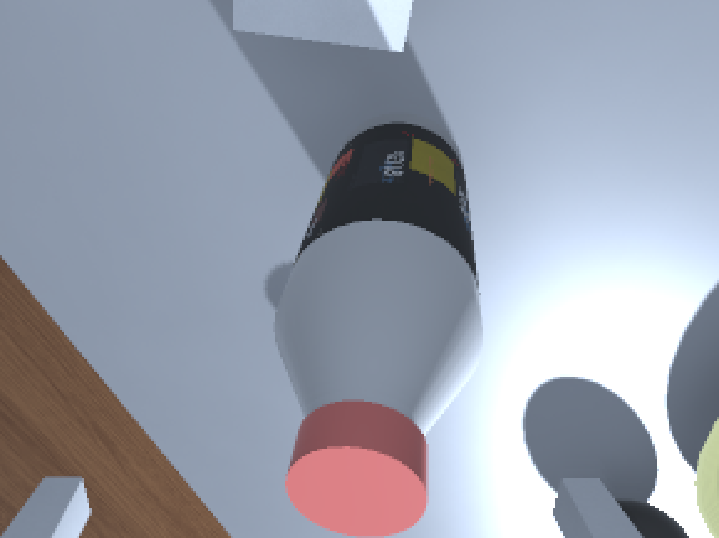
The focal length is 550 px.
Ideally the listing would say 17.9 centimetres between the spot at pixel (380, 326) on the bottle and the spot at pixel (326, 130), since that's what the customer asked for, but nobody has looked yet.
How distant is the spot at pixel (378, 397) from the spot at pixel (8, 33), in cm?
24.1 centimetres
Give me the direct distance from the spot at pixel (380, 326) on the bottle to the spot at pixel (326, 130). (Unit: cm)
14.4 centimetres
